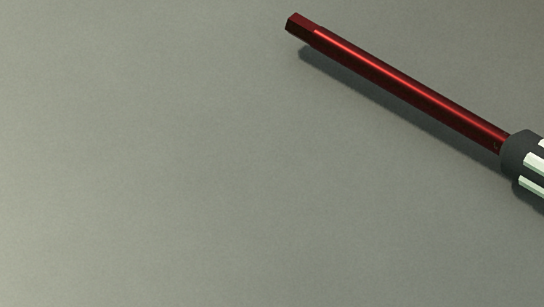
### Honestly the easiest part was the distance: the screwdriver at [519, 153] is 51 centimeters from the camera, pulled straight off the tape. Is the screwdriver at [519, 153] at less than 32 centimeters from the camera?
Nope.

